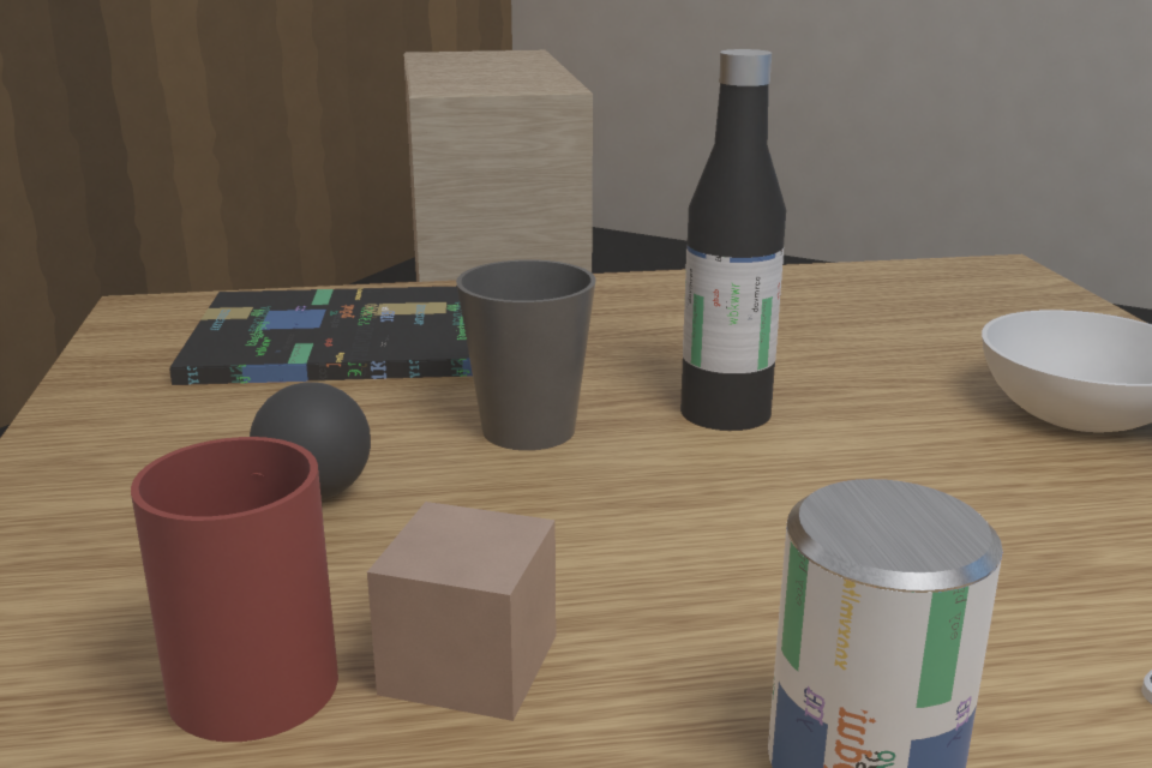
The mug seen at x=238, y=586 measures 6.8cm across.
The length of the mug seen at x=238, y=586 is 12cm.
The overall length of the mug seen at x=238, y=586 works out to 12cm.
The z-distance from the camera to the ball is 59.3cm.
